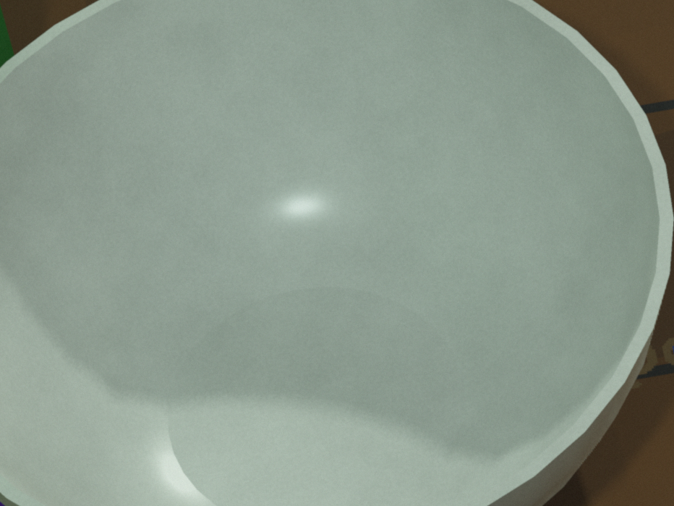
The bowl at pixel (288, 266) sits 860 mm from the camera.
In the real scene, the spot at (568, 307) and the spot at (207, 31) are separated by 109 mm, point to point.
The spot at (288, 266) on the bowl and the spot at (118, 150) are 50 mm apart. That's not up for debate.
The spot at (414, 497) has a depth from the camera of 822 mm.
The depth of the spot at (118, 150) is 857 mm.
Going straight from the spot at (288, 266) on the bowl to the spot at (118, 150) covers 50 mm.
